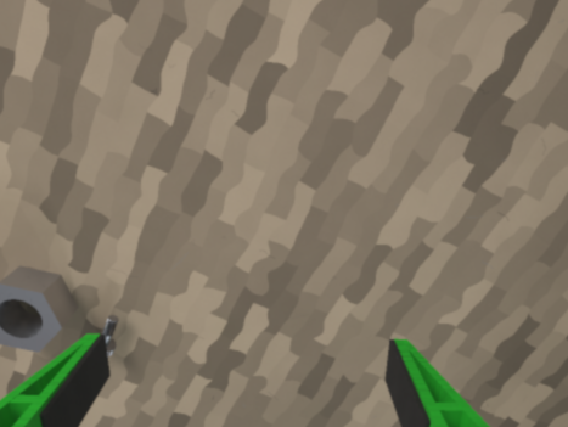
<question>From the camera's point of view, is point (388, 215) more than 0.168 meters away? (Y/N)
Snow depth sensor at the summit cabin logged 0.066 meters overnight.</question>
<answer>Y</answer>
